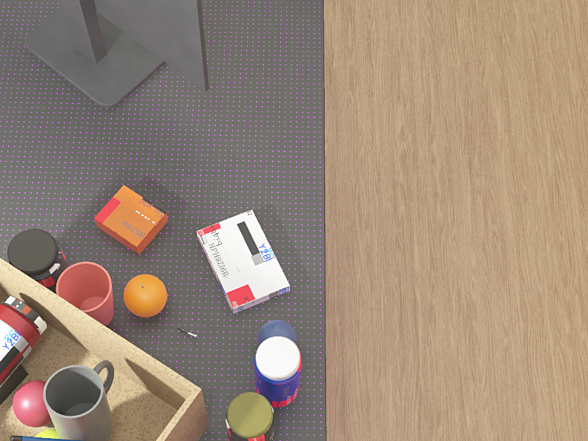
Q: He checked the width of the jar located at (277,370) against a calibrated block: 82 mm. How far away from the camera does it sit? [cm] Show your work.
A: Physical size ≈ 8.2 cm, as given
Edge pixels: (254, 371), (299, 371)
Apparent size = 299 − 254 = 45 px
Focal length ≈ 860 px
Distance from the camera = focal length × physical size ÷ apparent size = 860 × 8.2 ÷ 45 = 156.7 cm
